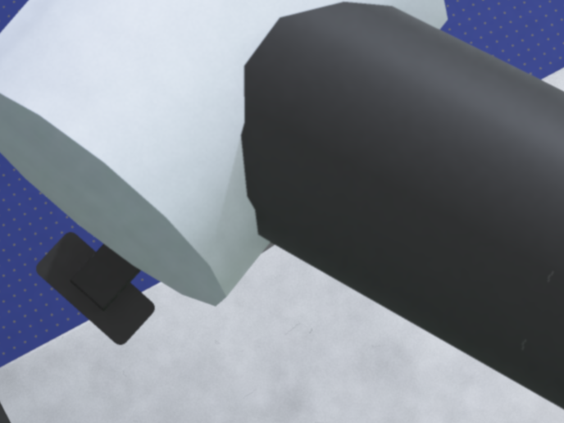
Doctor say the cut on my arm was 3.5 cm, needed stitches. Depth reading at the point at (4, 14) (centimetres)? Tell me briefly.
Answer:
Depth: 180.9 centimeters.
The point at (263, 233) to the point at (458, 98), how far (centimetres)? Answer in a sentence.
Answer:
The distance is about 7.1 centimeters.
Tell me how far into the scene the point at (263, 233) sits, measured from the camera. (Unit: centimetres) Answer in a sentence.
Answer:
The camera is 53.4 centimeters from the point at (263, 233).
